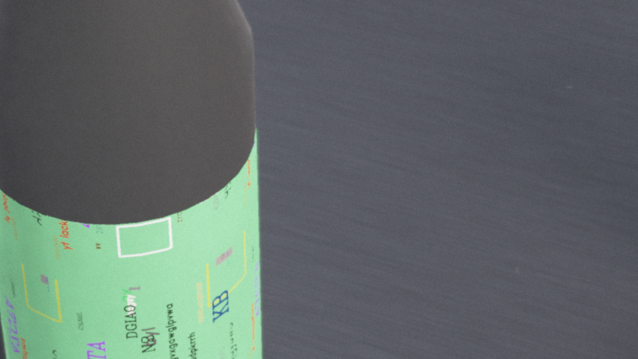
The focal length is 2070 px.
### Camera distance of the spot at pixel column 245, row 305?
~46.4 cm

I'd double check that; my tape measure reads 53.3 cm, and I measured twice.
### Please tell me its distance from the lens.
53.3 cm

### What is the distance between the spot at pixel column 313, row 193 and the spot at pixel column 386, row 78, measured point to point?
~6.8 cm

